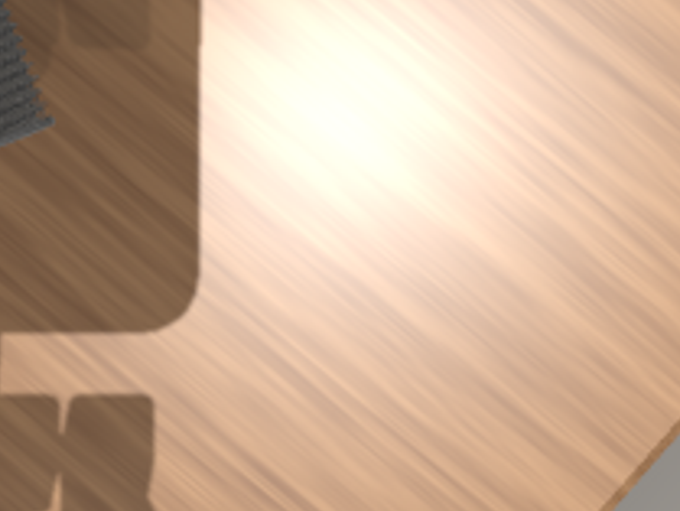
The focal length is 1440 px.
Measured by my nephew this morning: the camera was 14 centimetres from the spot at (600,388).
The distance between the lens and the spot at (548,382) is 14 centimetres.
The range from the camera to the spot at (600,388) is 14 centimetres.
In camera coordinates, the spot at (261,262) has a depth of 14 centimetres.
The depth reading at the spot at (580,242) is 14 centimetres.
